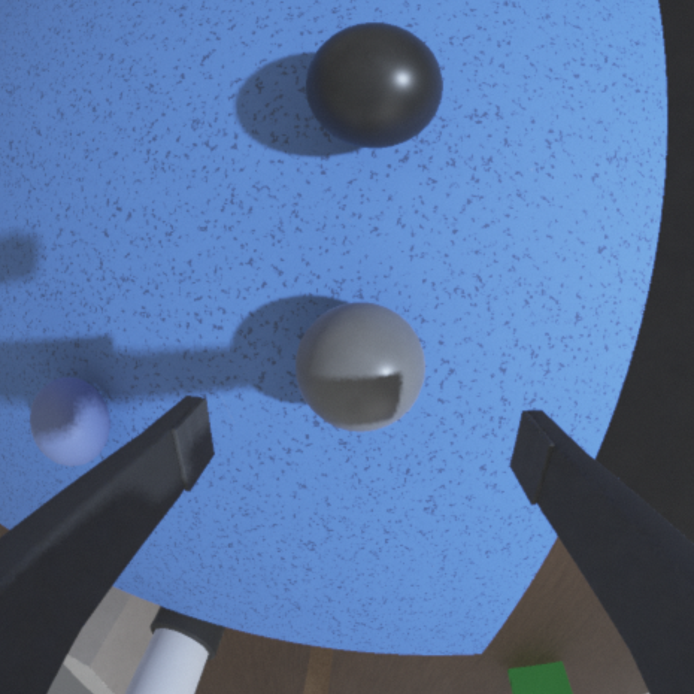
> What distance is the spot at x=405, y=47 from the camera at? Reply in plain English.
Somewhere near 4.7 inches.
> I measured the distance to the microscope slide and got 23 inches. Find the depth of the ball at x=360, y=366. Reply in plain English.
The ball at x=360, y=366 sits about 6.3 inches away.
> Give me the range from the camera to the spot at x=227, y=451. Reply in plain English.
Estimated at 10.1 inches.
